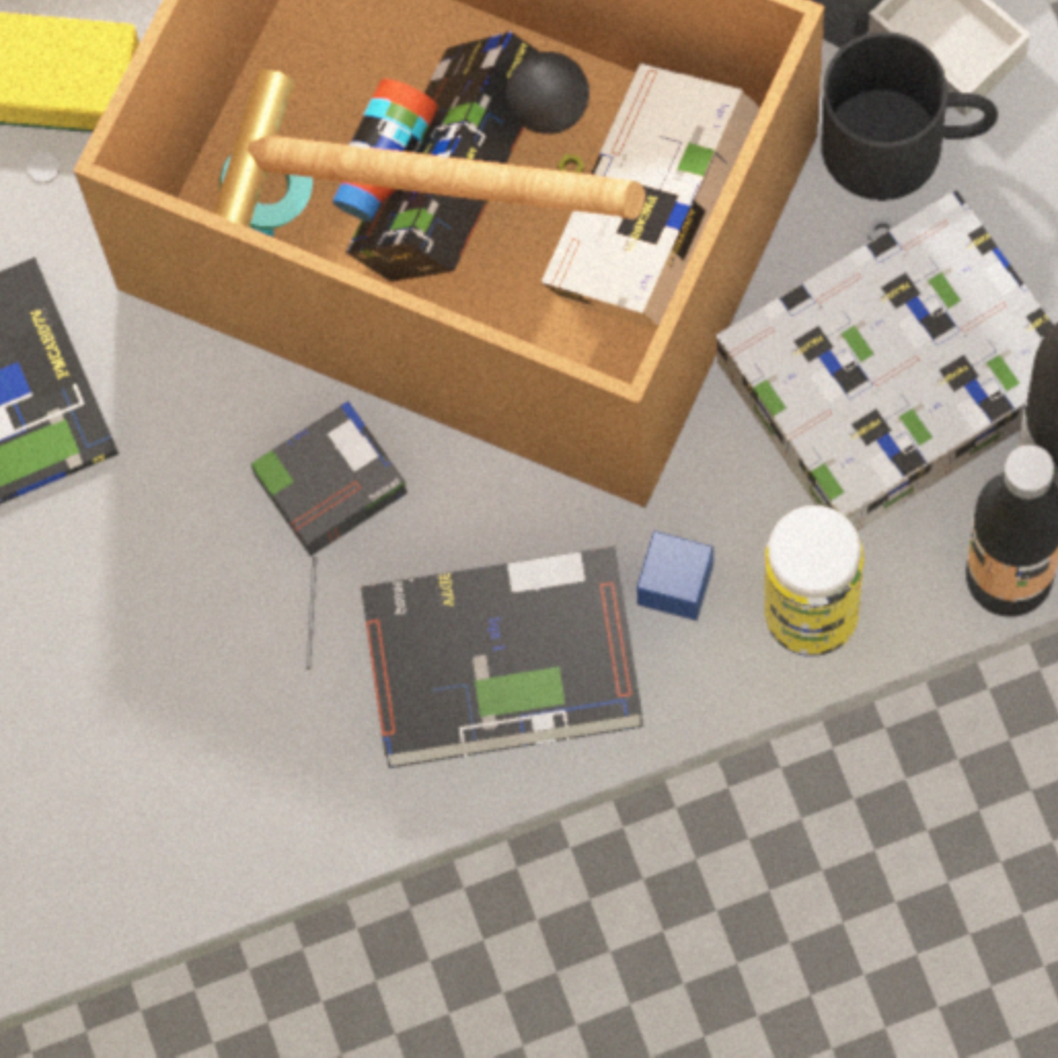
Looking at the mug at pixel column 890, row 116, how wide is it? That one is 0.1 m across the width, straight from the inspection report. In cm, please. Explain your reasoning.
True size ~ 10.0 cm (given)
So the width is 10.0 cm.
